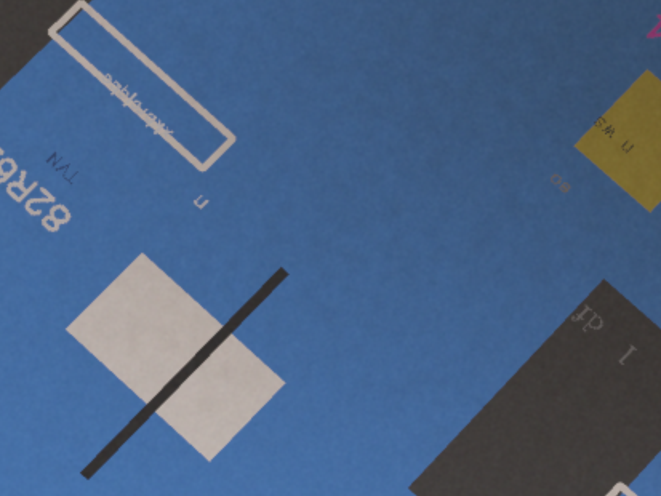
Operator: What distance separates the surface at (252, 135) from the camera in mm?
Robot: 365
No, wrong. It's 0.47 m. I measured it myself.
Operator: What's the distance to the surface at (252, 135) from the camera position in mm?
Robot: 470
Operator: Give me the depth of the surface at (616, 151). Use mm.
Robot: 472
